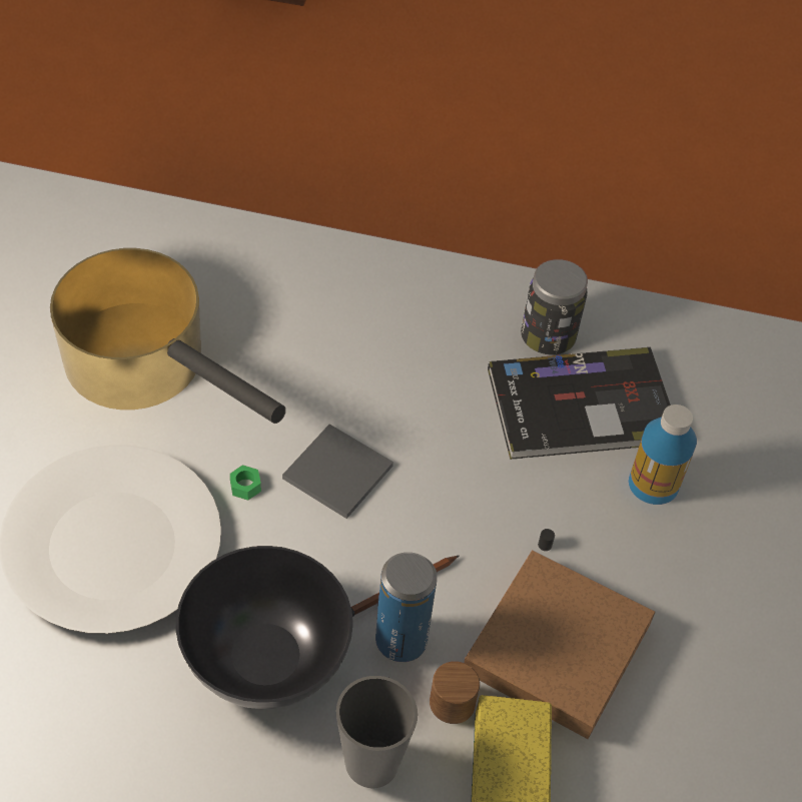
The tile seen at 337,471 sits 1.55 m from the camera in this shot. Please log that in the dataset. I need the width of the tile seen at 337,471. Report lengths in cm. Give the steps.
Depth = 155.0 cm (given)
Endpoints: (305, 450), (371, 491)
Span in pixels = √((371 - 305)² + (491 - 450)²) = 78 px
Focal length ≈ 1400 px
Actual span = depth × span in pixels / focal length = 155.0 × 78 / 1400 = 8.6 cm
